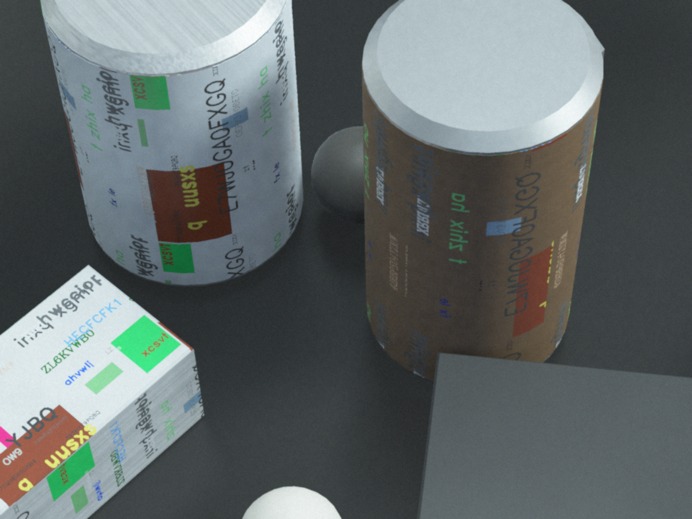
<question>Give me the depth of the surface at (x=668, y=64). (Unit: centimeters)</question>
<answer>63.4 cm</answer>
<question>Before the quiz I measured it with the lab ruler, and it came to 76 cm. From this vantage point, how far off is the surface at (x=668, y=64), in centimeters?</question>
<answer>76 cm</answer>
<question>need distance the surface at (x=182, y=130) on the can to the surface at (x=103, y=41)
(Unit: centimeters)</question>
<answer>4.3 cm</answer>
